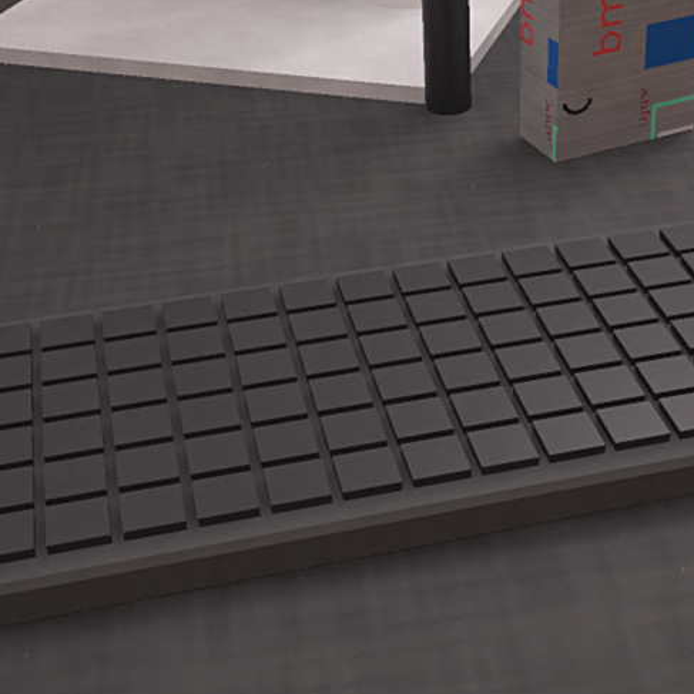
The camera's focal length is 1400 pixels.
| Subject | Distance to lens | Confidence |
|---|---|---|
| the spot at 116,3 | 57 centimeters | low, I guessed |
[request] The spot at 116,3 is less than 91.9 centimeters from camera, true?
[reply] Yes.
